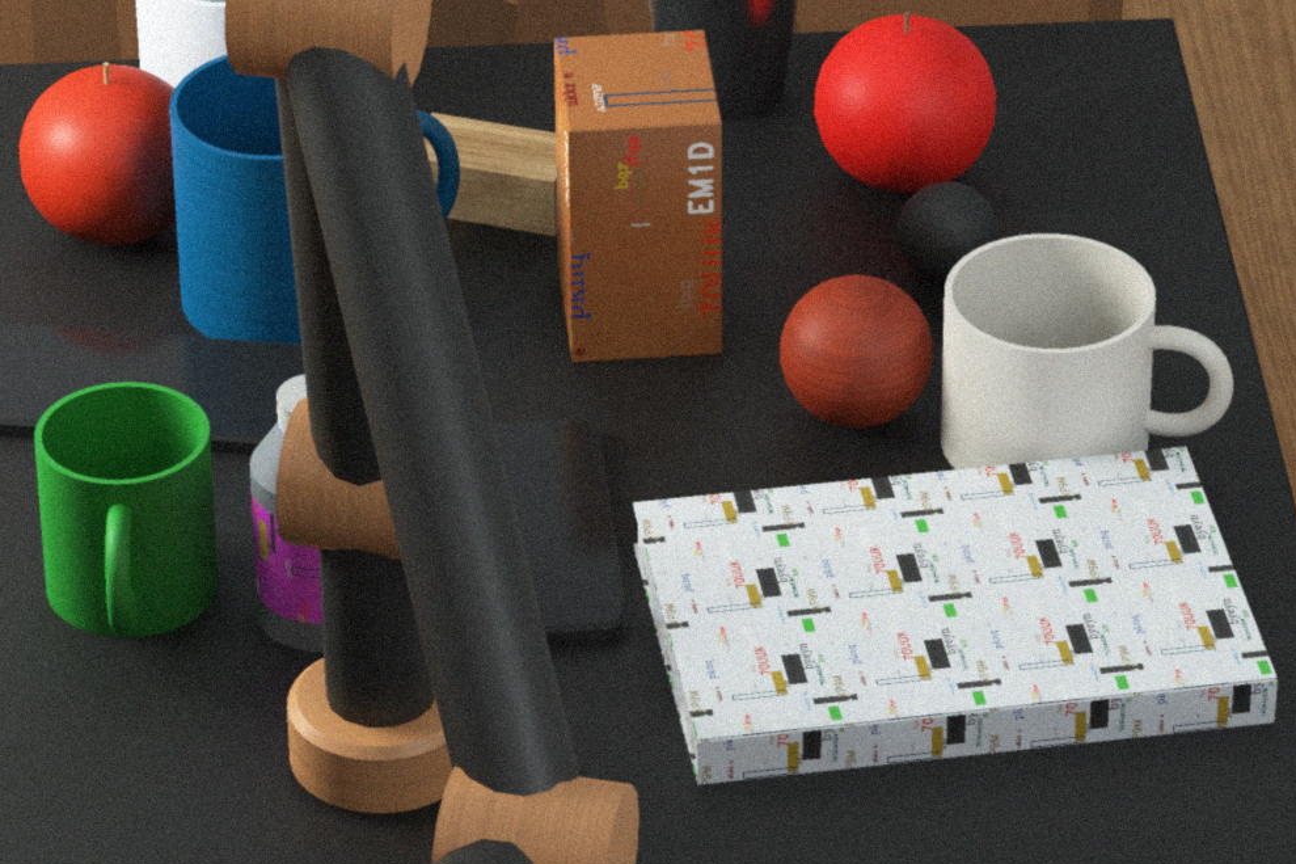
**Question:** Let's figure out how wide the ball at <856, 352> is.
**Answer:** 0.2 ft.

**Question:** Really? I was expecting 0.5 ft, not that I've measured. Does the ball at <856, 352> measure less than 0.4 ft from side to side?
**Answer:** Yes.

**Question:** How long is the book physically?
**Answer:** 0.8 ft.

